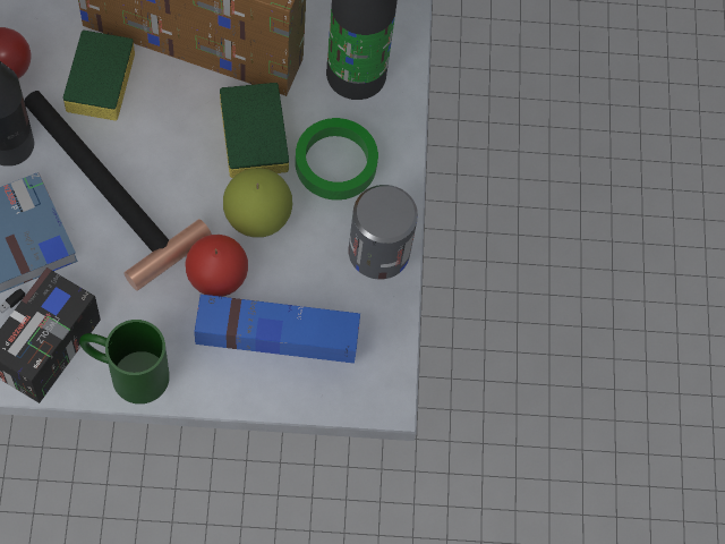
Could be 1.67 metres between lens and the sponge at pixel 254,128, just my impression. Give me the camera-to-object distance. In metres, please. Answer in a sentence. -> Its depth is about 1.96 metres.
